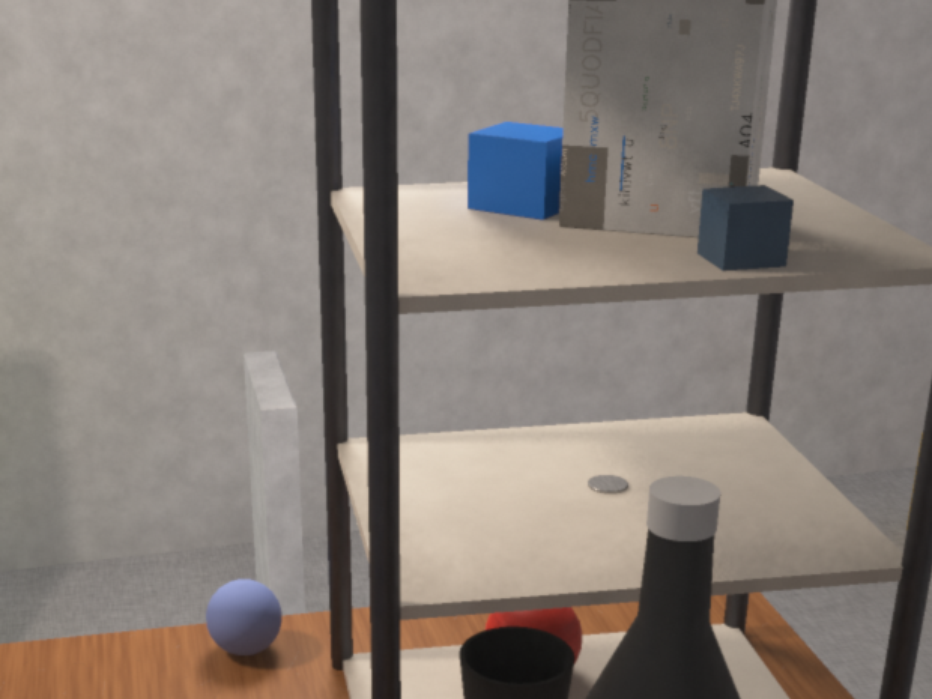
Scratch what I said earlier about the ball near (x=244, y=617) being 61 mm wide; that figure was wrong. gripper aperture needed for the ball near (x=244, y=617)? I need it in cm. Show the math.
Depth ≈ 105.5 cm
Opposite edges: (217, 644), (270, 590)
Apparent size = √((270 - 217)² + (644 - 590)²) = 76 px
Focal length ≈ 1430 px
Real size = depth × apparent size / focal length = 105.5 × 76 / 1430 = 5.6 cm
